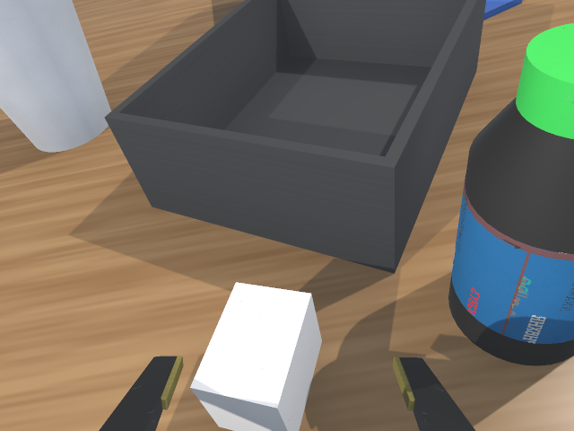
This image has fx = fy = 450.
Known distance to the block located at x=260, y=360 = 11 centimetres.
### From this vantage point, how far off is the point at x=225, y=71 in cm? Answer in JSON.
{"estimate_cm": 21.6}

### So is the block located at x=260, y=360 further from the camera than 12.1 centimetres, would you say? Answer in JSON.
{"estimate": false}

